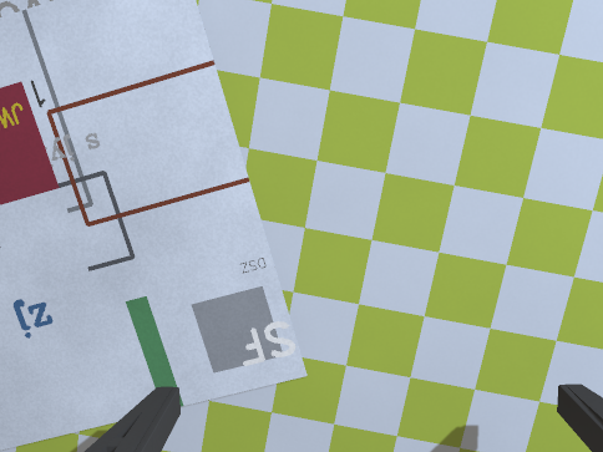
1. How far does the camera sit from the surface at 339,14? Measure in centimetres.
Estimated at 13.4 cm.
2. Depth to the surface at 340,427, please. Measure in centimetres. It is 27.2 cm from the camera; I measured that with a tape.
The stated value is 27.2 cm.
